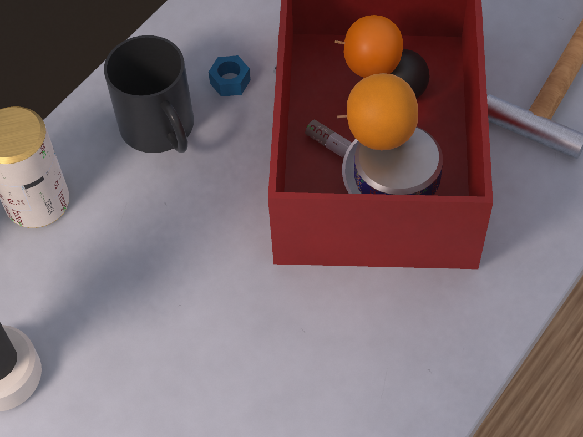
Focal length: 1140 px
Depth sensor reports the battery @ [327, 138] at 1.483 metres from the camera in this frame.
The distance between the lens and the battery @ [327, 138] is 1.483 metres.
